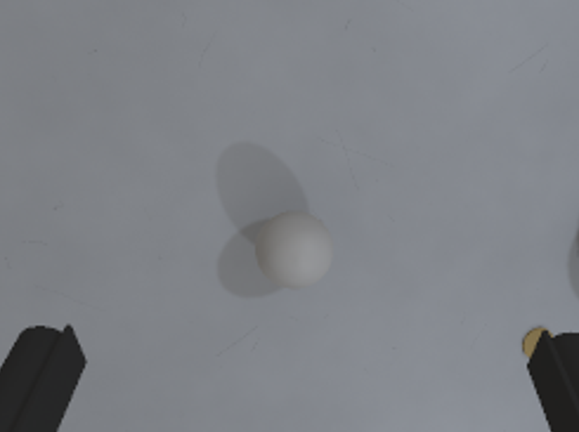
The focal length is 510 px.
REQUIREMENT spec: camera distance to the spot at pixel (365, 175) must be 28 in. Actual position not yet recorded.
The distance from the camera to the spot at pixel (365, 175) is 11.8 in.
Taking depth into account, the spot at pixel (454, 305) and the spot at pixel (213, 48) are 8.3 in apart.
